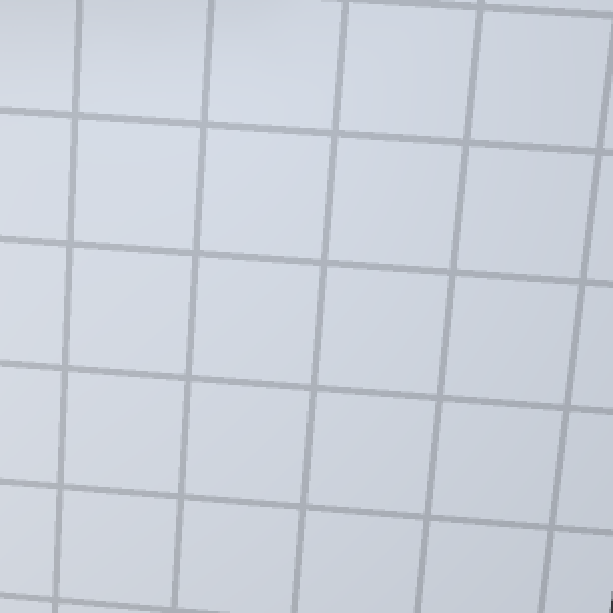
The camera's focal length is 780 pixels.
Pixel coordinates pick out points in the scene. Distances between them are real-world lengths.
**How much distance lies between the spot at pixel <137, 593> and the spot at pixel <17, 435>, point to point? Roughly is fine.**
~6 cm

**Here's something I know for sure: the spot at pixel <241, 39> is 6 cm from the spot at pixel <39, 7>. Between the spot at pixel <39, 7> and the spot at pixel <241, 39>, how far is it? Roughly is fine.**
6 cm

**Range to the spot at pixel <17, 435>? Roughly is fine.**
~24 cm

